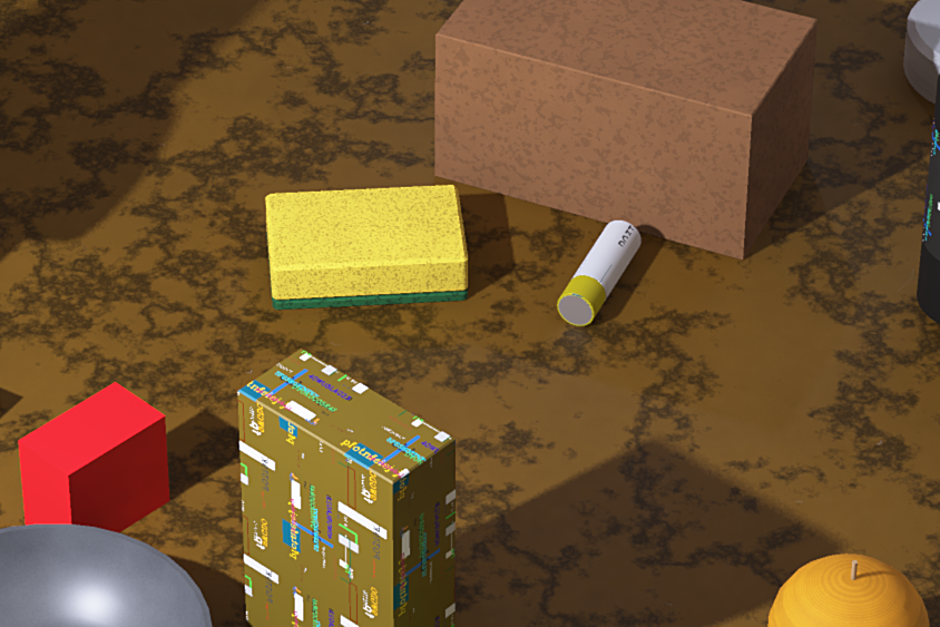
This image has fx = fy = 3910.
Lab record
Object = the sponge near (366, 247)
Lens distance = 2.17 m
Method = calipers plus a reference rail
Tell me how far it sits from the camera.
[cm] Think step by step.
Depth ~ 217.0 cm (given)
Answer: 217.0 cm
